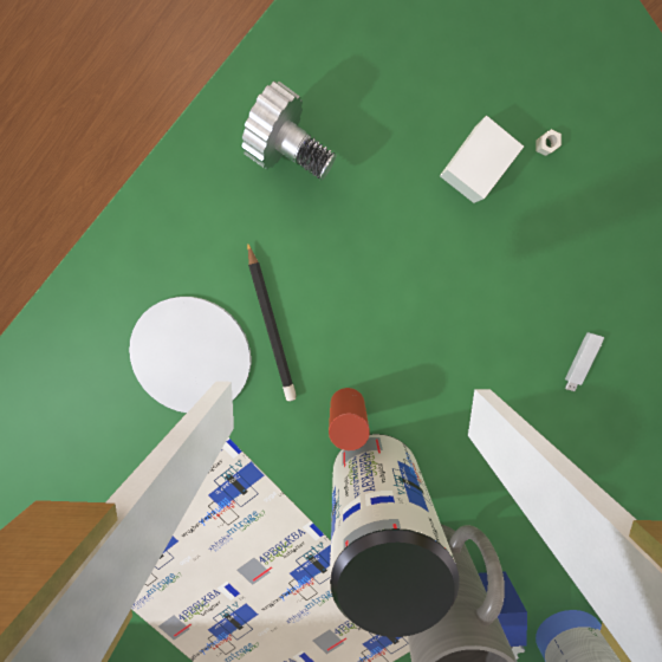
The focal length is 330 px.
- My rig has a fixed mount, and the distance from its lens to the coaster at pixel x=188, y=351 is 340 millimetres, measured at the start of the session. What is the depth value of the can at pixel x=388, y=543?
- 224 millimetres
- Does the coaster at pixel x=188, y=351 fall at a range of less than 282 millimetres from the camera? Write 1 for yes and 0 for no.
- 0
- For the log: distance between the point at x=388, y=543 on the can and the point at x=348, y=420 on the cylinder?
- 97 millimetres
